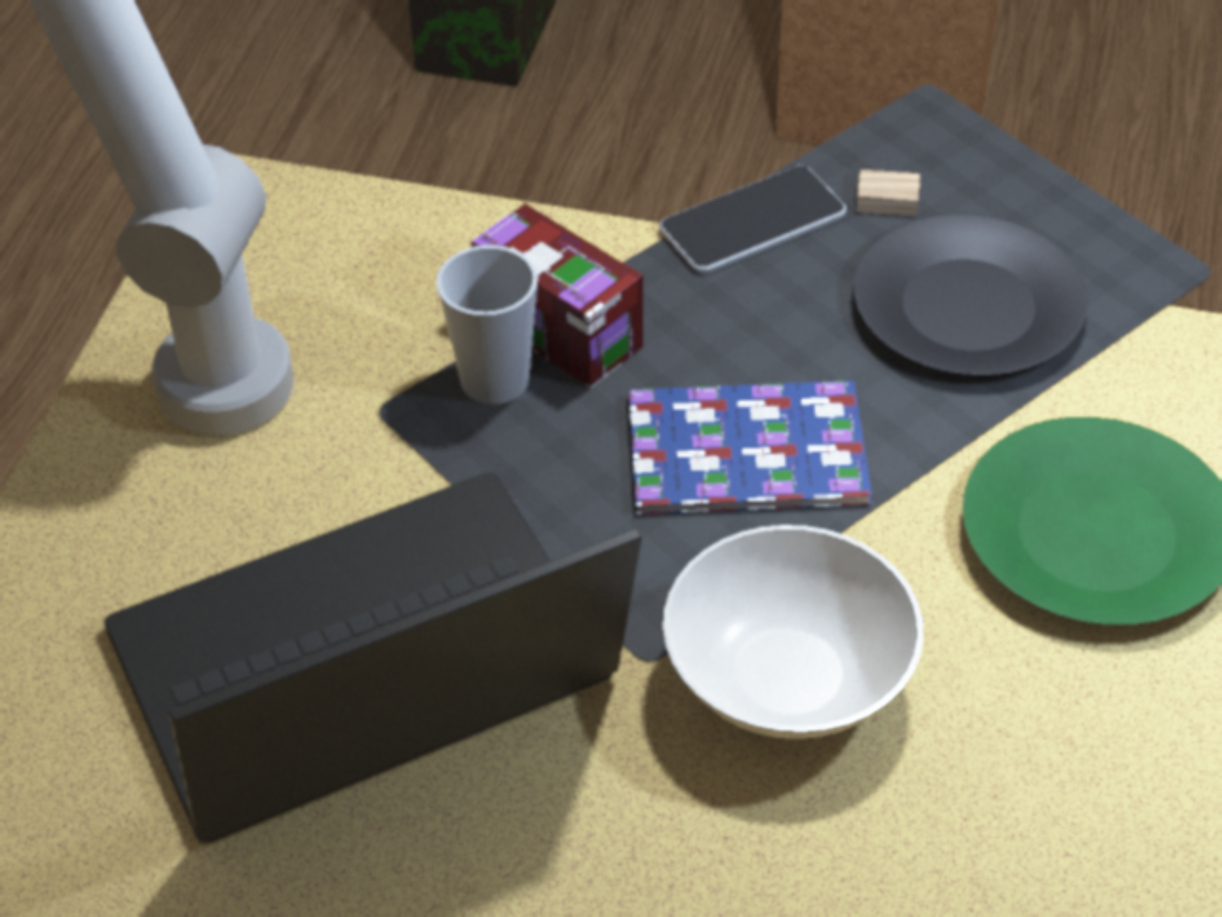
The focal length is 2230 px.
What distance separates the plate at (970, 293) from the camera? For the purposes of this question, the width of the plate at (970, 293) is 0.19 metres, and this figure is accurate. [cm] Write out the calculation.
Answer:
Physical size = 19.0 cm (from the question)
Endpoints: (856, 294), (1087, 294)
Size in the image = 1087 − 856 = 231 px
Distance = focal length × physical size / size in the image = 2230 × 19.0 / 231 = 183.4 cm
